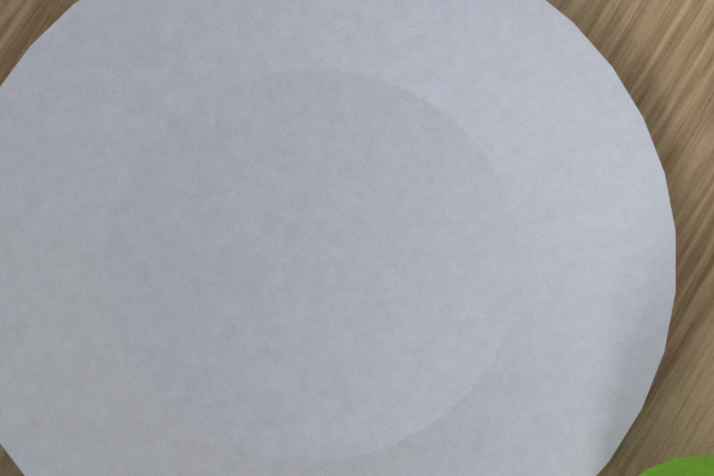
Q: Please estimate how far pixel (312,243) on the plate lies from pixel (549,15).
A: 12.2 cm
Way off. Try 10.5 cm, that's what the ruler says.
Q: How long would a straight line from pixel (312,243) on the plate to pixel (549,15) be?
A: 10.5 cm
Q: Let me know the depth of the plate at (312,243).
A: 86.8 cm
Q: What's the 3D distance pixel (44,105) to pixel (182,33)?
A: 5 cm
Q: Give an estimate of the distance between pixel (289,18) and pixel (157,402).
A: 13.2 cm
